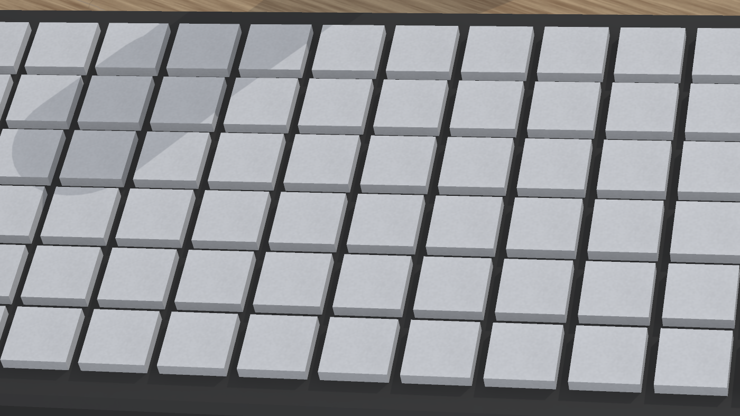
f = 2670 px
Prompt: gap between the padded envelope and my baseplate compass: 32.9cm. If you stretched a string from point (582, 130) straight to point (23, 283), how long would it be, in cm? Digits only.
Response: 13.9

